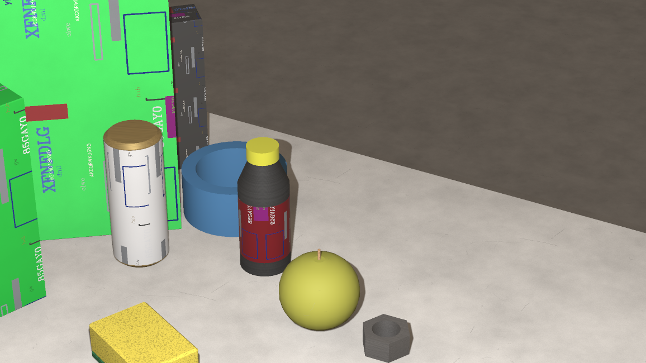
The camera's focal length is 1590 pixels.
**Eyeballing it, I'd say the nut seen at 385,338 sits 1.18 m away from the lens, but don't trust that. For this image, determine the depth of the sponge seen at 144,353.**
about 1.32 m

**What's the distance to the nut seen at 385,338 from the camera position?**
about 1.37 m

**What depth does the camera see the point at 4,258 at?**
about 1.4 m

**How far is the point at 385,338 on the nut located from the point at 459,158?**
about 1.86 m

